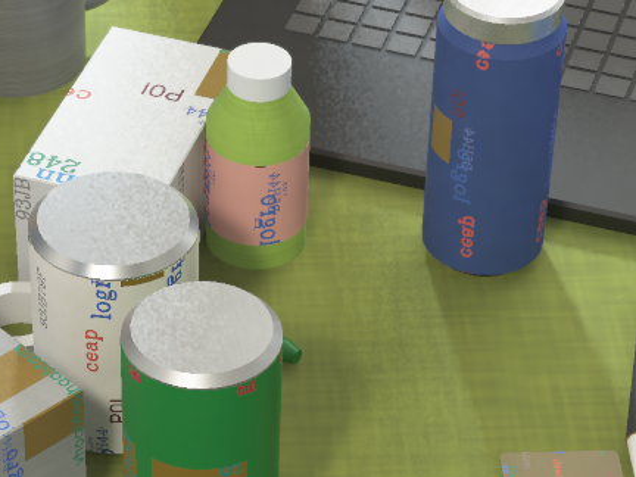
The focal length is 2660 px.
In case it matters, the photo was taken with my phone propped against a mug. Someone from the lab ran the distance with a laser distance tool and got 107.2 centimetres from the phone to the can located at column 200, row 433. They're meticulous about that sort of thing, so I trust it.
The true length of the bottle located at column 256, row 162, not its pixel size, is 11.3 centimetres.
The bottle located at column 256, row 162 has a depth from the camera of 125.6 centimetres.
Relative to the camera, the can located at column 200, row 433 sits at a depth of 107.2 centimetres.
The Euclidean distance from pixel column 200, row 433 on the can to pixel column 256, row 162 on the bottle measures 22.2 centimetres.
